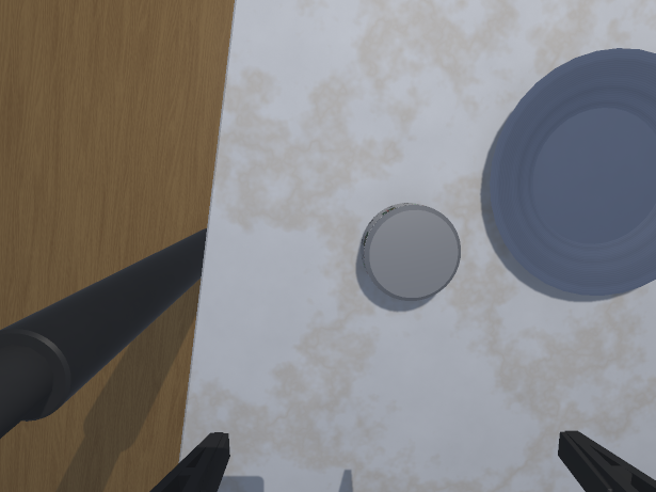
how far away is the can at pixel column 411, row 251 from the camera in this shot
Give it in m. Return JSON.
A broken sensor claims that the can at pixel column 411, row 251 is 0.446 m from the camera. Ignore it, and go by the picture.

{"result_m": 0.365}

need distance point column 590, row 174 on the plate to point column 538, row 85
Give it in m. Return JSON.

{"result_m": 0.099}

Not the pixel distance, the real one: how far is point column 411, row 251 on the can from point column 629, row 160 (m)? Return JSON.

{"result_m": 0.224}

